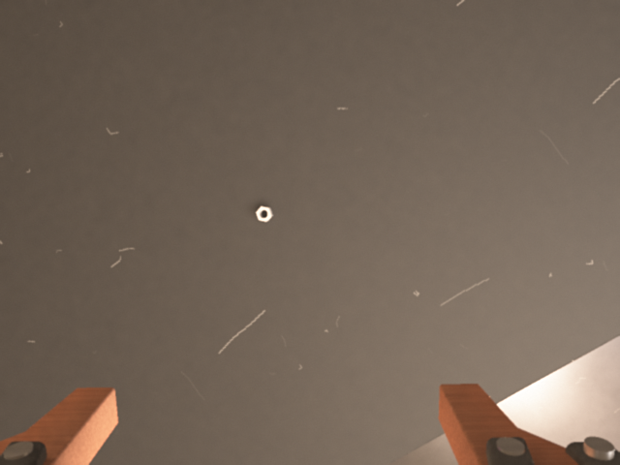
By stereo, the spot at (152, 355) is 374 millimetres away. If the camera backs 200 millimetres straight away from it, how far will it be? 574 millimetres.
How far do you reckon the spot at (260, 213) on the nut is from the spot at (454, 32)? 173 millimetres.
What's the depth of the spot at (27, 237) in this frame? 380 millimetres.
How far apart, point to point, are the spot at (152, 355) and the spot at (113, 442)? 81 millimetres.
